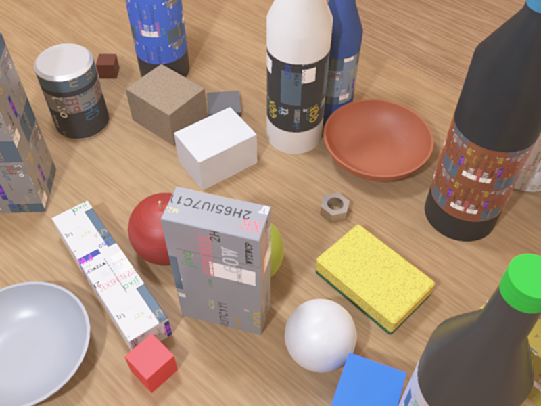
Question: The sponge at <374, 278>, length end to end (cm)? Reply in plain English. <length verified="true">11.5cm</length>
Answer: The longest visible dimension of the sponge at <374, 278> is 11.5cm.

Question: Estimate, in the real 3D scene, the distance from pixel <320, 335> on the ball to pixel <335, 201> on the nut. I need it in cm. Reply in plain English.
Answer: The distance from pixel <320, 335> on the ball to pixel <335, 201> on the nut is 22.4cm.

